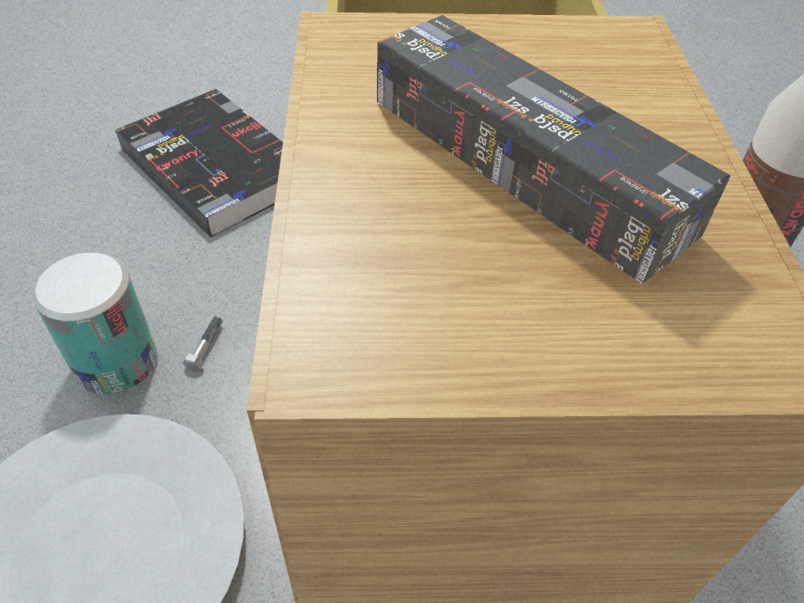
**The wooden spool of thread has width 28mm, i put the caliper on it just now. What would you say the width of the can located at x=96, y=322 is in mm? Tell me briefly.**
I'd estimate 71mm.

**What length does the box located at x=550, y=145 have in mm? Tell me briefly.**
183mm or so.

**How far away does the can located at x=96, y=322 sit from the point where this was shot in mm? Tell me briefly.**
About 558mm from the camera.

